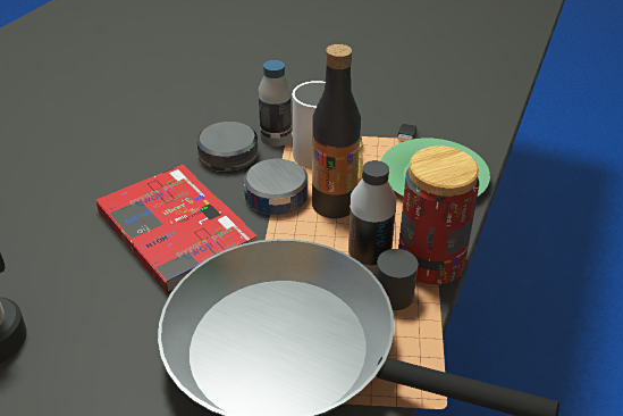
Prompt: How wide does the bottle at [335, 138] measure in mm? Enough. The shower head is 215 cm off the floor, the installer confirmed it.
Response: 58 mm

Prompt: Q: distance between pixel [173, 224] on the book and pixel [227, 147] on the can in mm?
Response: 154 mm

